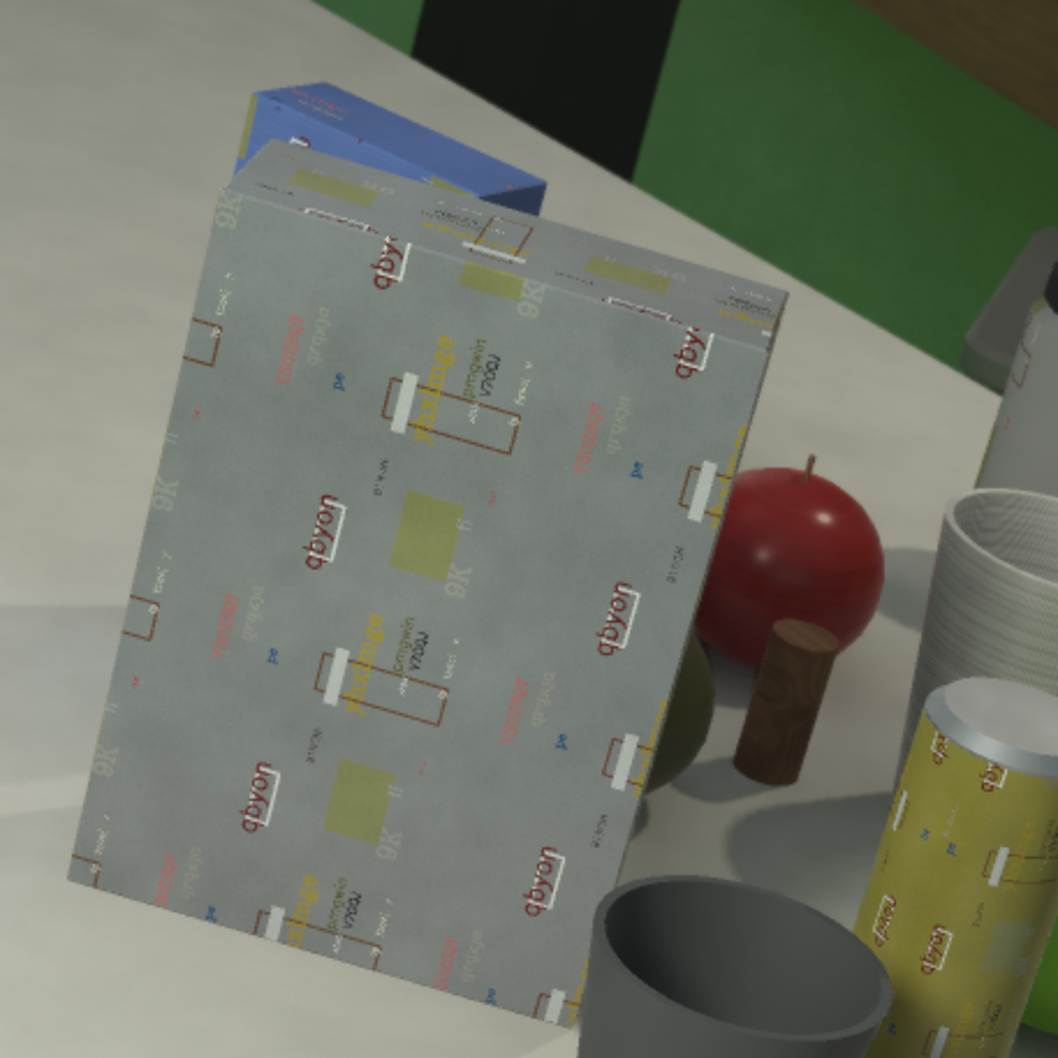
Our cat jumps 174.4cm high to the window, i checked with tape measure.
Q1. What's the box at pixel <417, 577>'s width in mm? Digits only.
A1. 152

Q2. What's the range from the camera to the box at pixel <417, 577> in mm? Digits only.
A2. 968

